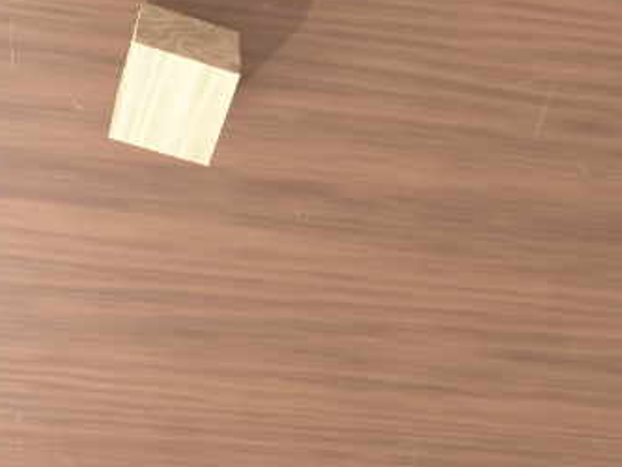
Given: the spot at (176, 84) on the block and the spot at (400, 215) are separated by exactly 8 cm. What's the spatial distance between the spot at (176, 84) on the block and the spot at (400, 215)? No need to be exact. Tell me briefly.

I get 8 cm.

